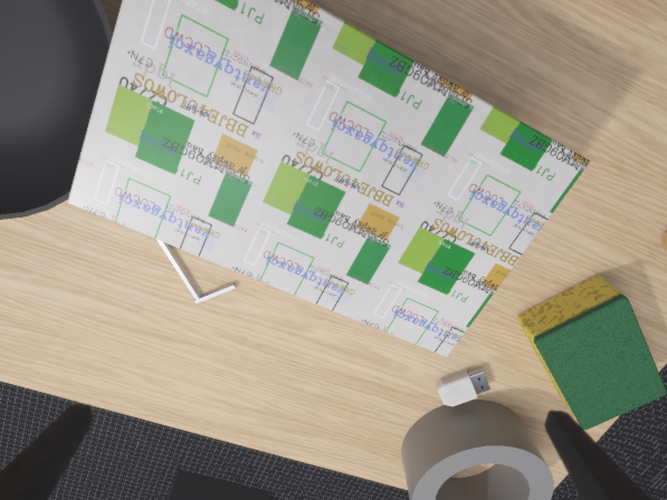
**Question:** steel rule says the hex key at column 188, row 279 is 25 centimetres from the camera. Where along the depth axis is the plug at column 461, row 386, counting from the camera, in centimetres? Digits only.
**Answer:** 28

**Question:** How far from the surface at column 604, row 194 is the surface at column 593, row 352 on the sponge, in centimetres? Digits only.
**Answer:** 9

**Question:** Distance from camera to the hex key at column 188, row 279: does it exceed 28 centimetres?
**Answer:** No.

